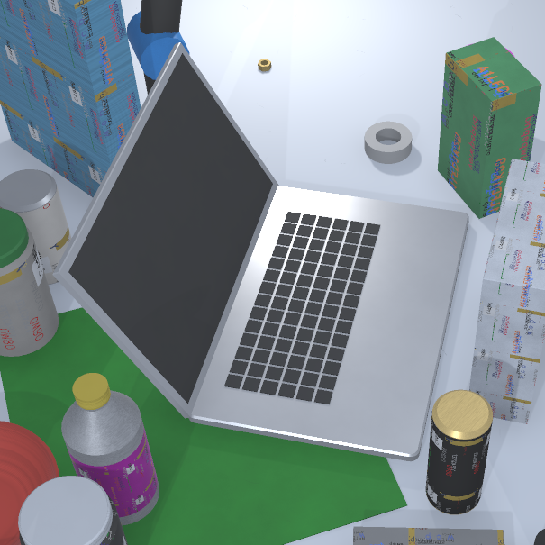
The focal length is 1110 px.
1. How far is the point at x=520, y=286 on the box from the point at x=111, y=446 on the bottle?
Close to 382 millimetres.
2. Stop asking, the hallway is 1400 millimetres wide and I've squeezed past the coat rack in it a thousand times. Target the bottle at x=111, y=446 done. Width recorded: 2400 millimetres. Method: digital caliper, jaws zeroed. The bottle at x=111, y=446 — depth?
Maybe 960 millimetres.
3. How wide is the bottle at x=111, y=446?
2400 millimetres can't be right. It looks like about 68 millimetres.
